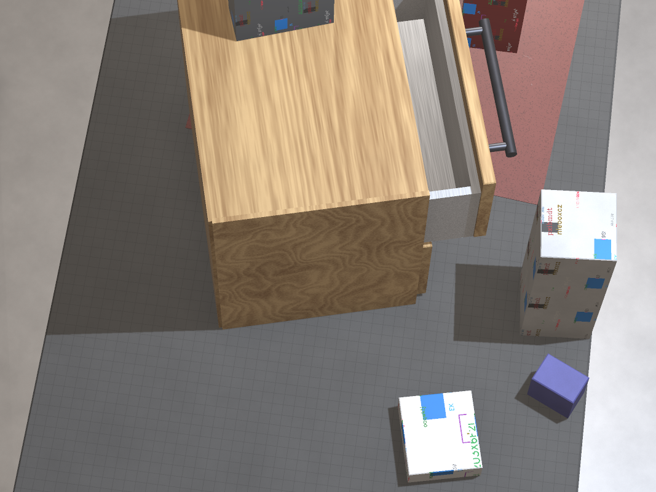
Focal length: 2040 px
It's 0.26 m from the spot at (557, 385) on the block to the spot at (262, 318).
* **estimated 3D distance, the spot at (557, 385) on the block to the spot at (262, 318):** 0.26 m
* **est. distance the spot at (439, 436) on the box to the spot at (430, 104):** 0.28 m
